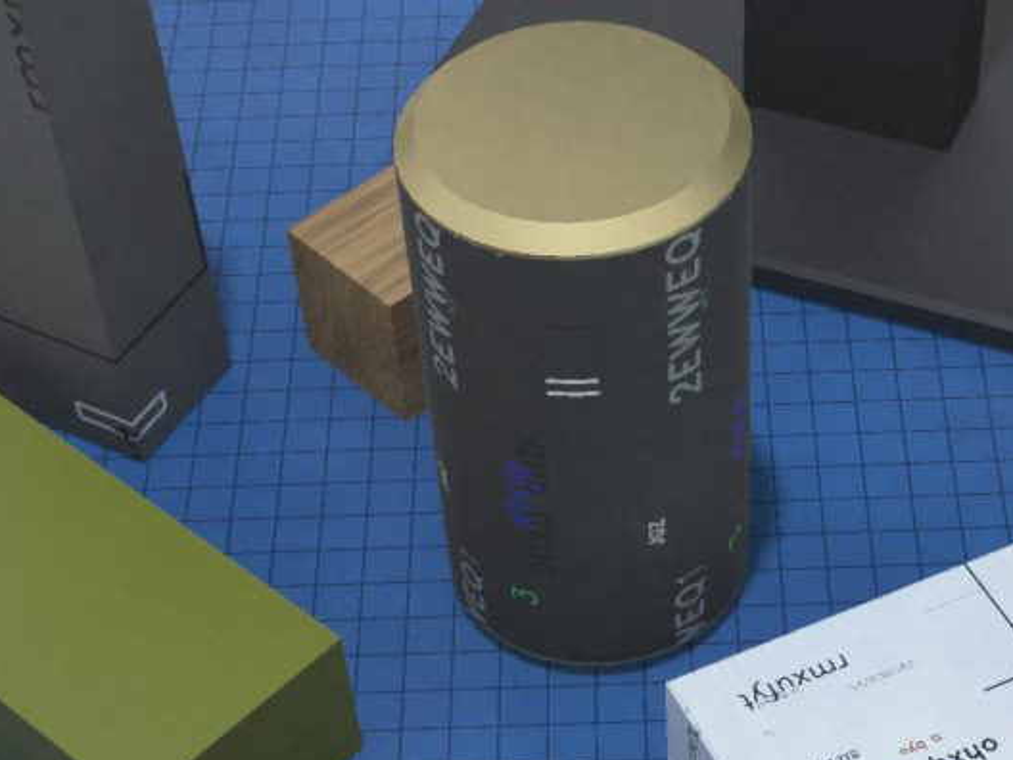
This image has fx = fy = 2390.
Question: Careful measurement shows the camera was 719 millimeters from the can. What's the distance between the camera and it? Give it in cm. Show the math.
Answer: Depth = 71.9 cm (as stated)
No estimate is needed, so the answer is 71.9 cm.
